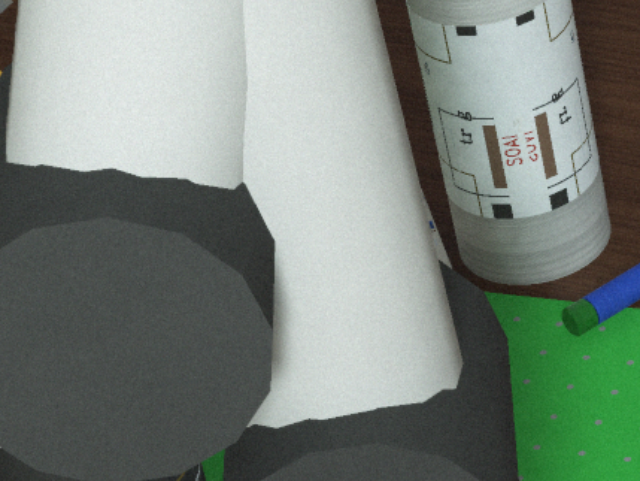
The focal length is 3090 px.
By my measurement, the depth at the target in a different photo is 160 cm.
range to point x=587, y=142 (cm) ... 148.3
